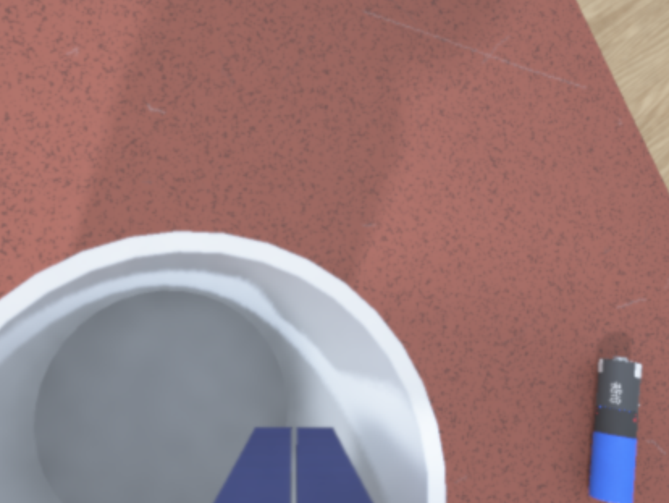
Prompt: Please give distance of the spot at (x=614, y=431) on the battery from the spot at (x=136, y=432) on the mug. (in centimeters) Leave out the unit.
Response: 17

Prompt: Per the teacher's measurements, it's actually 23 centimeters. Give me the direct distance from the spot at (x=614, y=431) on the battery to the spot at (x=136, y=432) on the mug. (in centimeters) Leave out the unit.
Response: 23

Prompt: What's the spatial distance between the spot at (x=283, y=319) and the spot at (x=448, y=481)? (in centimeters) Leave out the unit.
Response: 15

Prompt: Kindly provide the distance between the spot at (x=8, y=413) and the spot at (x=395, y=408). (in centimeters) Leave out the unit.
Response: 13

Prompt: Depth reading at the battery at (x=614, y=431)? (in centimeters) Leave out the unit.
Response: 32

